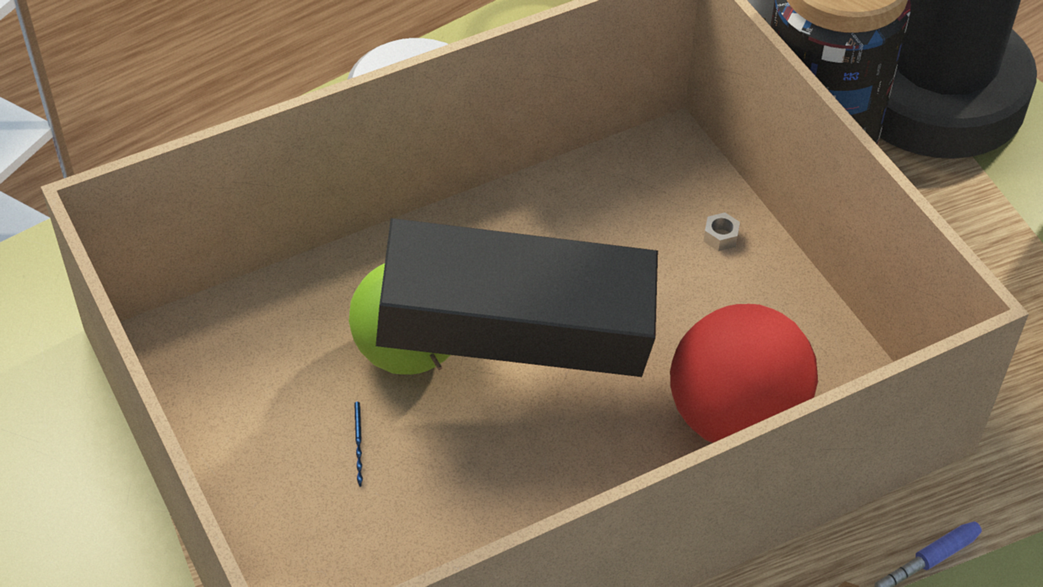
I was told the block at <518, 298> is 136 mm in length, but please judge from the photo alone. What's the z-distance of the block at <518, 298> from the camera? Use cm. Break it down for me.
Actual span ≈ 13.9 cm
Edge pixels: (382, 282), (655, 314)
Apparent span = sqrt((655 - 382)^2 + (314 - 282)^2) = 275 px
Focal length ≈ 1740 px
Depth = focal length * actual span / apparent span = 1740 * 13.9 / 275 = 87.9 cm
